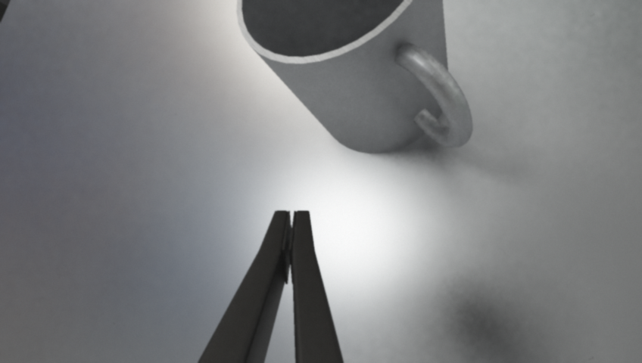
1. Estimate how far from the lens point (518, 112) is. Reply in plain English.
Looks like 198 millimeters.
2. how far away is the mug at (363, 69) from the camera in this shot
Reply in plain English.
Somewhere near 138 millimeters.
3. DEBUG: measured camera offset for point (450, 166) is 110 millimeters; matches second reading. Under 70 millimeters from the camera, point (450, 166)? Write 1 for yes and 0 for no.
0
